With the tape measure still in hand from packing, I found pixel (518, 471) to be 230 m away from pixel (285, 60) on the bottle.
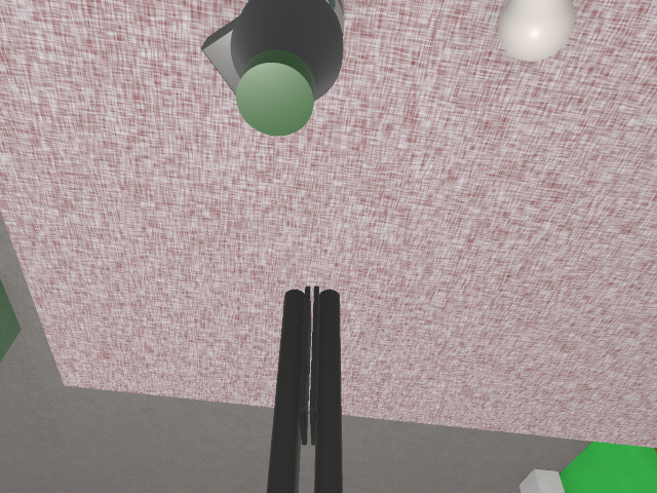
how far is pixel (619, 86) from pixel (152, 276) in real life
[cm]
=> Around 42.6 centimeters.
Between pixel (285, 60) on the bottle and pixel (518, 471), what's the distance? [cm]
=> Roughly 231 centimeters. The 230 m figure must have the wrong number or unit.
